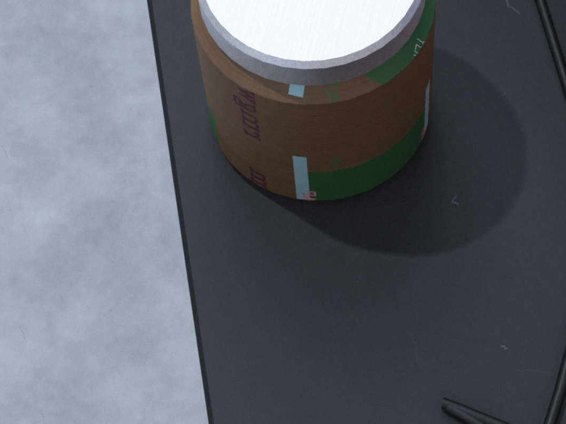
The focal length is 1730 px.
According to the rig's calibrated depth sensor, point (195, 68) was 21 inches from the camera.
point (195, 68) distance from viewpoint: 21 inches
